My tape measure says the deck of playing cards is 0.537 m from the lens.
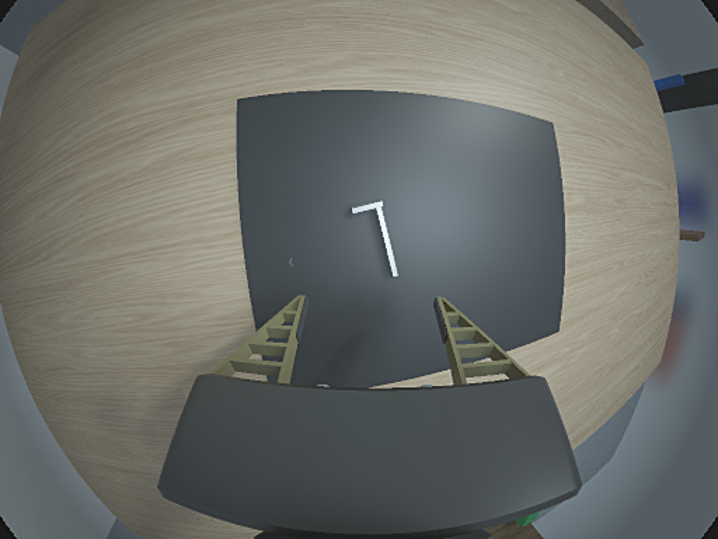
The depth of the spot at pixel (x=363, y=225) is 0.172 m.
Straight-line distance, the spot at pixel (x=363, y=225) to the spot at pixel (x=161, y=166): 0.147 m.
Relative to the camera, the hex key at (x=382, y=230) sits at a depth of 0.169 m.
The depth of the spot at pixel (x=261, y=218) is 0.159 m.
